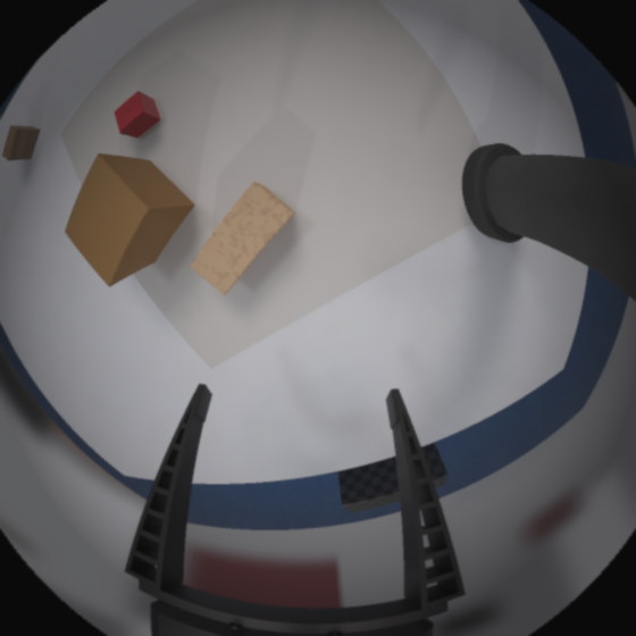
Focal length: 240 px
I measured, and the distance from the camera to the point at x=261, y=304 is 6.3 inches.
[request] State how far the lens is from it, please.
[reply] In camera coordinates, the point at x=261, y=304 has a depth of 6.3 inches.
